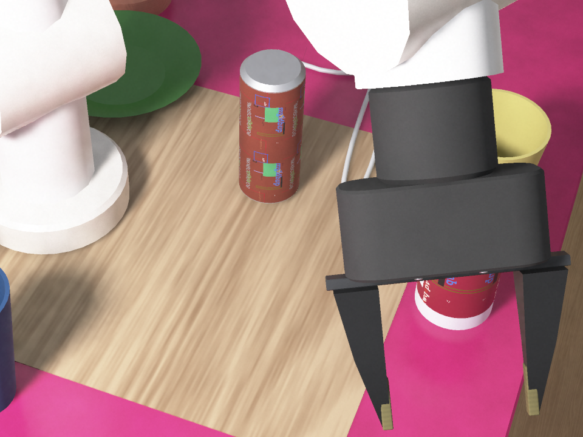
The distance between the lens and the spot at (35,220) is 0.95 metres.
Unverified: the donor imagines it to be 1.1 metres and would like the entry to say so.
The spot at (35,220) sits 0.95 metres from the camera.
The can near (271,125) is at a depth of 0.95 metres.
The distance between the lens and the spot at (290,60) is 0.947 metres.
